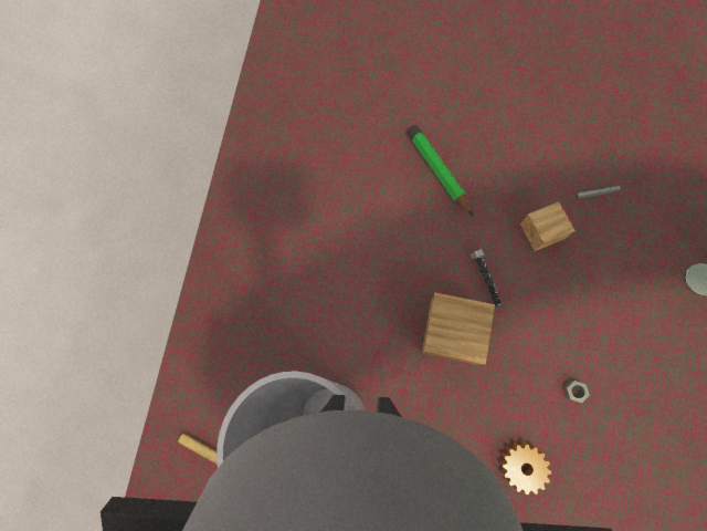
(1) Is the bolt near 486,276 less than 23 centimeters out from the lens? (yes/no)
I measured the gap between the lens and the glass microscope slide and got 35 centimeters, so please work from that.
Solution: no
